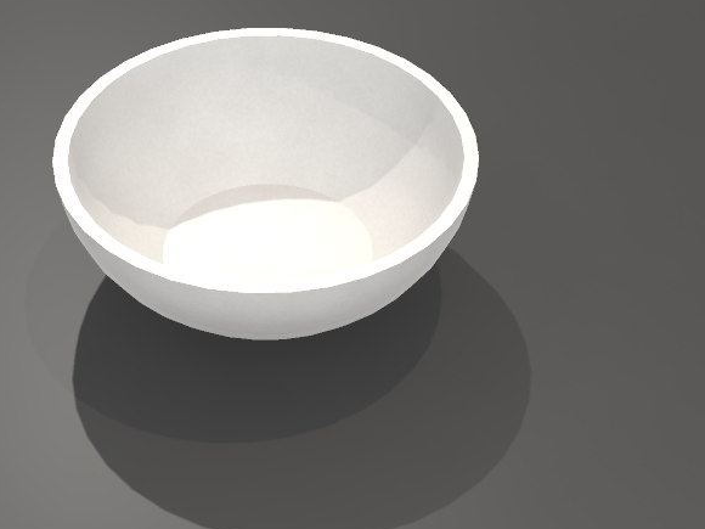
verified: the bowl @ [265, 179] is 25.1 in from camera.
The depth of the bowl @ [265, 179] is 25.1 in.
